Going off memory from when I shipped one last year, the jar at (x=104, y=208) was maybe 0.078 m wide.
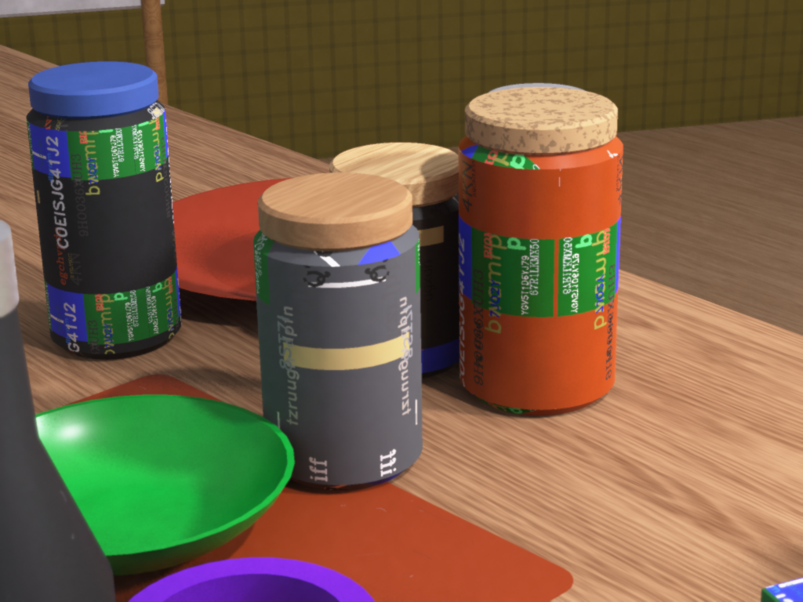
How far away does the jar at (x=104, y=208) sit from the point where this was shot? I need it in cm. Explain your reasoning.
Real span ≈ 7.1 cm
Endpoints: (37, 216), (171, 204)
Span in pixels = √((171 − 37)² + (216 − 204)²) = 135 px
Focal length ≈ 1590 px
Depth = focal length × real span ÷ span in pixels = 1590 × 7.1 ÷ 135 = 83.6 cm
